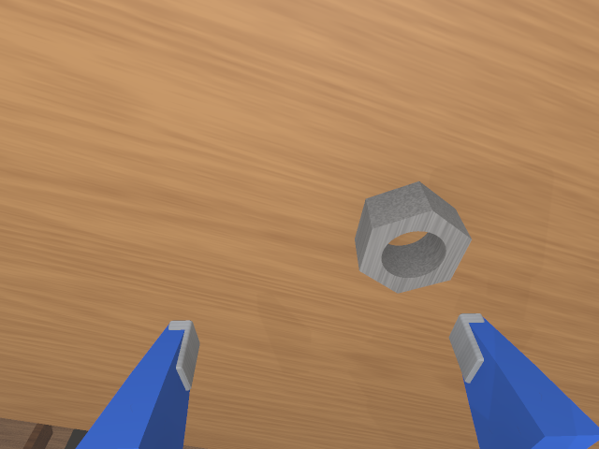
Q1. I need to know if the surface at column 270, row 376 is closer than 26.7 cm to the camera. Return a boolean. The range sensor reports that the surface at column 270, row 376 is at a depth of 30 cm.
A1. false

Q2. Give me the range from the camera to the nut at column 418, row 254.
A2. around 20.1 cm

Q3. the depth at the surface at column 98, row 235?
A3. around 21.1 cm

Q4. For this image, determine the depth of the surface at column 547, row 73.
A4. around 15.2 cm

